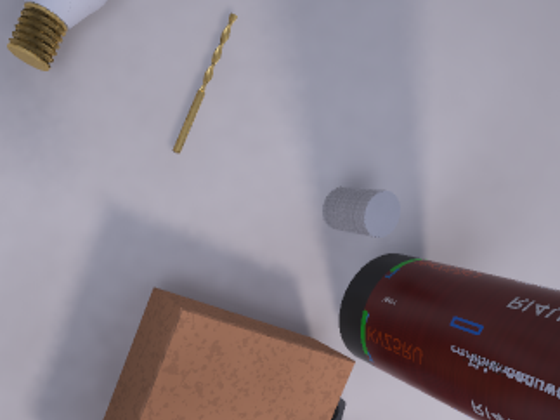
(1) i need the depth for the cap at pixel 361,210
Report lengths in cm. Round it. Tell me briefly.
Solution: Approximately 21 cm.
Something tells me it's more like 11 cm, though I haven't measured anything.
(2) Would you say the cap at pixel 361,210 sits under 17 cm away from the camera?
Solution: no
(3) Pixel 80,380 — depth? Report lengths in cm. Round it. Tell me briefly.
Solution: Estimated at 17 cm.
